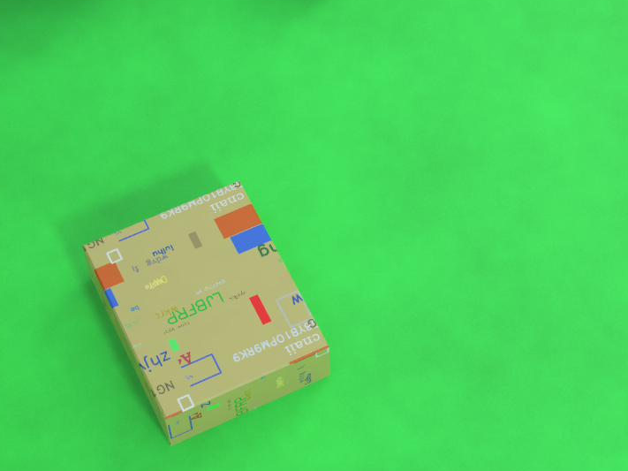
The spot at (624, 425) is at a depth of 71 cm.
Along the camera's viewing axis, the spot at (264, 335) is 70.2 cm out.
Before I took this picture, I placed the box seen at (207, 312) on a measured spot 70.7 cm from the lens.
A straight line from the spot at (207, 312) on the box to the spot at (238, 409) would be 4.1 cm long.
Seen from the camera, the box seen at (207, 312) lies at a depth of 70.7 cm.
